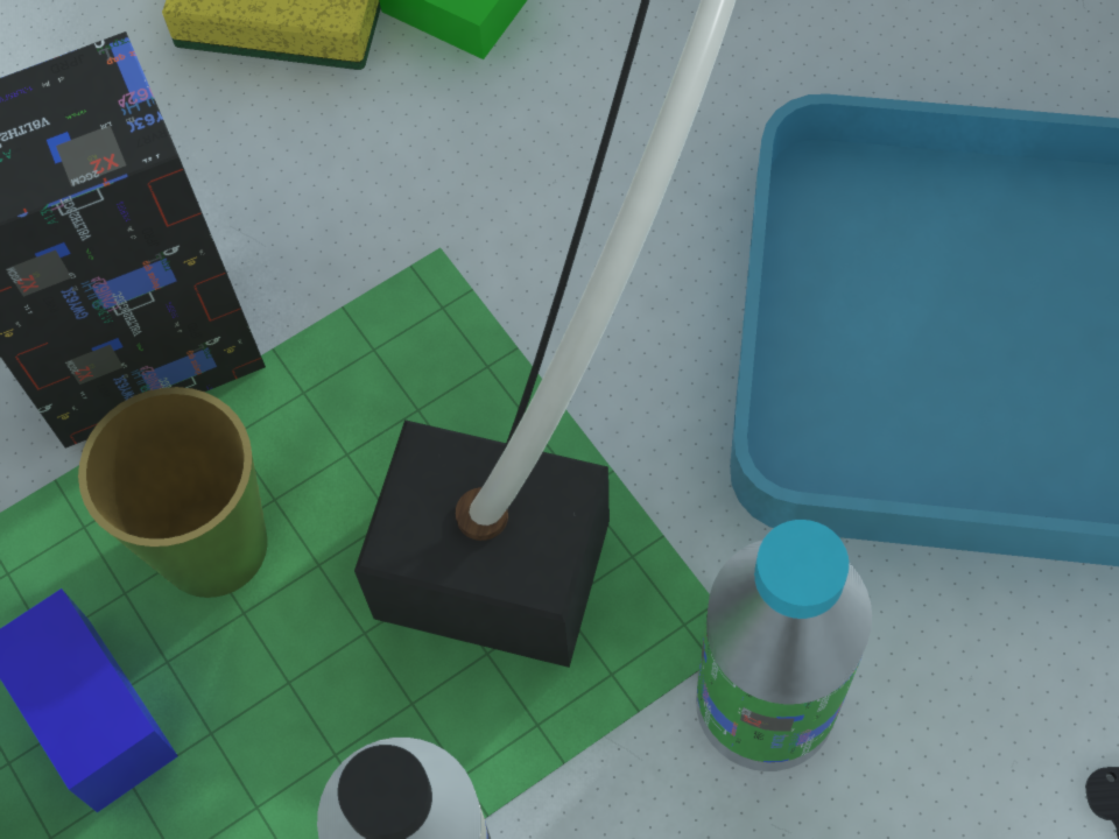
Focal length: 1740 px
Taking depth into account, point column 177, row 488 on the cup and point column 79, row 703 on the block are 0.1m apart.
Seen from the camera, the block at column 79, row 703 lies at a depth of 0.68m.
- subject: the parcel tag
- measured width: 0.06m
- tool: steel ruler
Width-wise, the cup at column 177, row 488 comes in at 0.07m.
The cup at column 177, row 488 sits 0.74m from the camera.
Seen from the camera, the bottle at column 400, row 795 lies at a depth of 0.57m.
